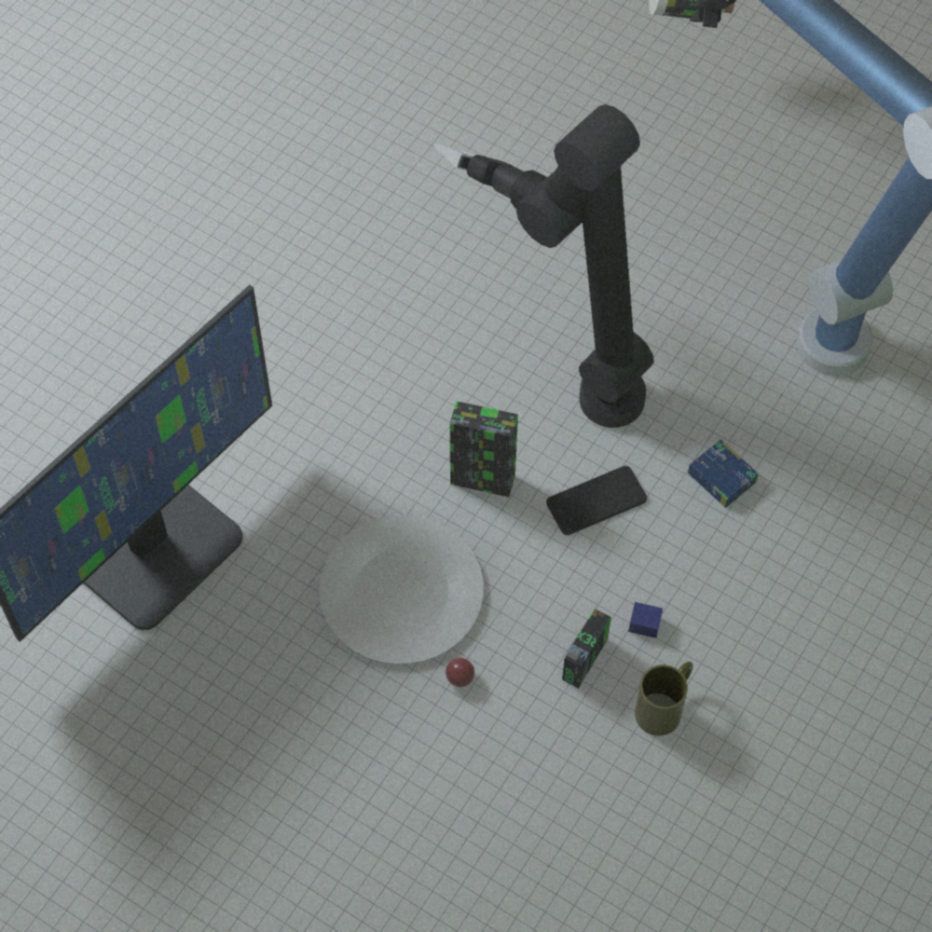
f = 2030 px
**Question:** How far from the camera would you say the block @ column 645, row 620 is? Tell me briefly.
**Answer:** Depth: 9.7 ft.

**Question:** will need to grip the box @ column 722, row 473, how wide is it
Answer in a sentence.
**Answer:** I'd put it at 0.3 ft.

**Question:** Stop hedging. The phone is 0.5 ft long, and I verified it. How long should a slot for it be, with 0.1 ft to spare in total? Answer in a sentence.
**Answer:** That would be 0.6 ft.

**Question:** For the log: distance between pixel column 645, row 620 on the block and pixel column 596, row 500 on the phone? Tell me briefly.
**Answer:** 0.8 ft

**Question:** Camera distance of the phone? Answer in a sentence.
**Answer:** That's 10.7 ft.

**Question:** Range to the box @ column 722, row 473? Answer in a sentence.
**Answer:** That's 10.7 ft.

